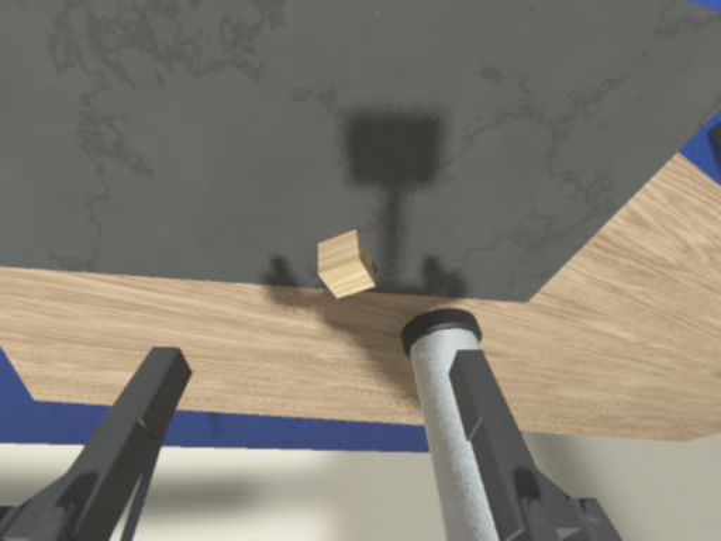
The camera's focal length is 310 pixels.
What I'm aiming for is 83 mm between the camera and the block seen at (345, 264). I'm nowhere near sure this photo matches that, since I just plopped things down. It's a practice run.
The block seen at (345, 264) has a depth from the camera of 216 mm.
